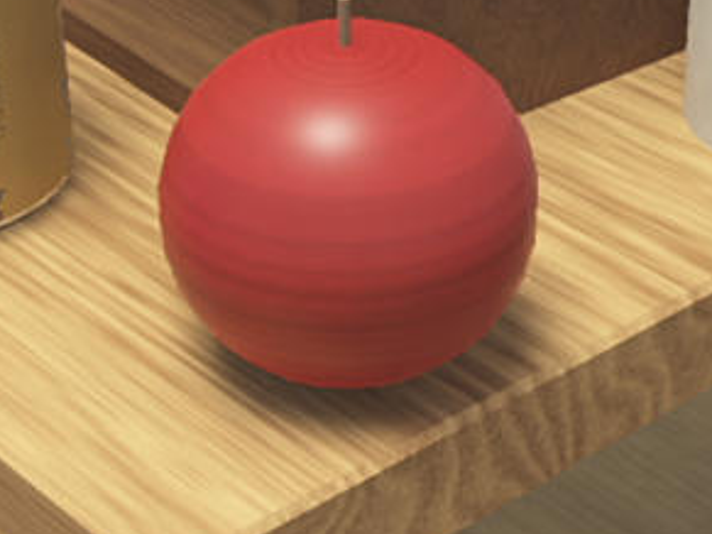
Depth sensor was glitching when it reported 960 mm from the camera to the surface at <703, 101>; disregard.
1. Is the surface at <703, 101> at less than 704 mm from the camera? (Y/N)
Y.
